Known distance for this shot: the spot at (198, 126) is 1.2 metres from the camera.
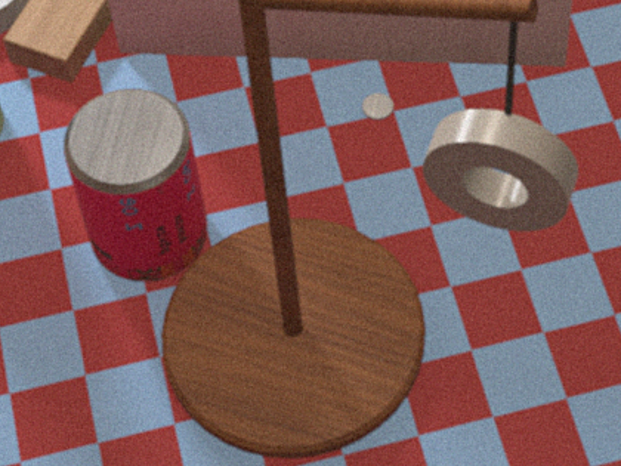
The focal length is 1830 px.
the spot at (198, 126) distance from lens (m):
1.2
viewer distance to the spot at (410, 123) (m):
1.192
